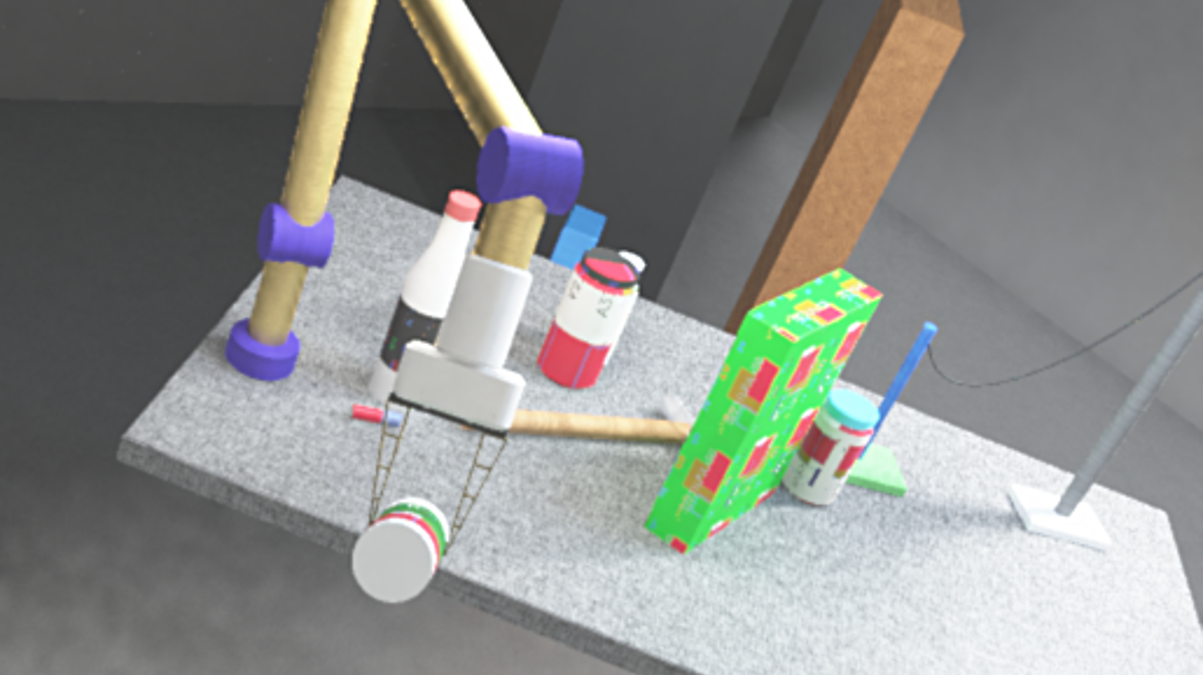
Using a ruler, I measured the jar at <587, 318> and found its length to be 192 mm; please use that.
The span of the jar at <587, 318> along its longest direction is 192 mm.
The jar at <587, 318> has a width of 85 mm.
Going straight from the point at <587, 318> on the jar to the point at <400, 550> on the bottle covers 826 mm.
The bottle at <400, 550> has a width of 66 mm.
